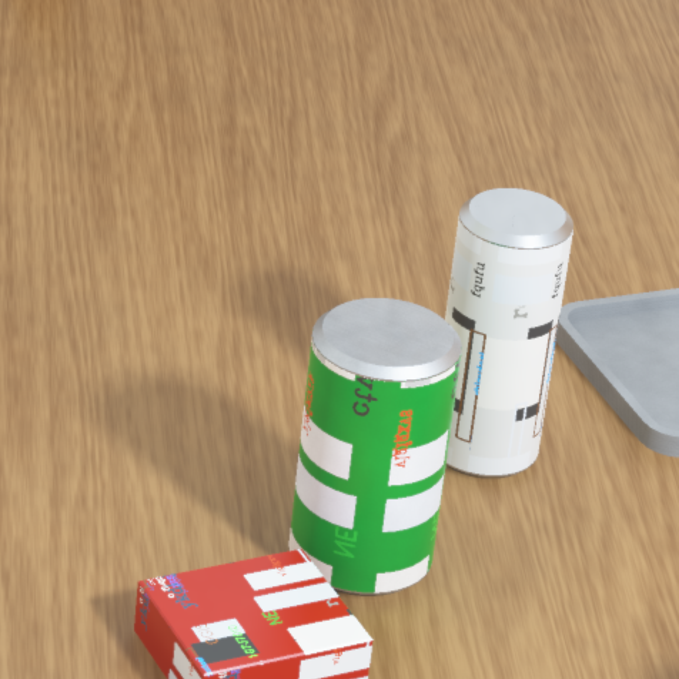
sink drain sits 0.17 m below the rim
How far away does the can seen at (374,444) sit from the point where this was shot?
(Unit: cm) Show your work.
Actual span ~ 13.3 cm
Endpoints: (355, 593), (392, 299)
Span in the image = sqrt((392 - 355)**2 + (593 - 299)**2) = 296 px
Focal length ~ 3220 px
Depth = focal length * actual span / span in the image = 3220 * 13.3 / 296 = 144.7 cm
